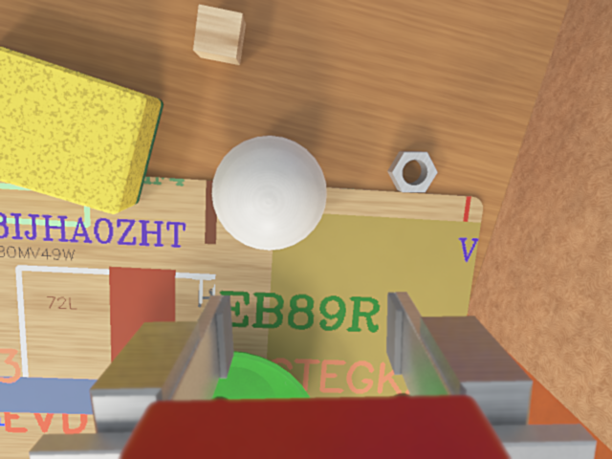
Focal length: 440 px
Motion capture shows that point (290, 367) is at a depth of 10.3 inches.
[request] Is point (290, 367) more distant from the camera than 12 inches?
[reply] no
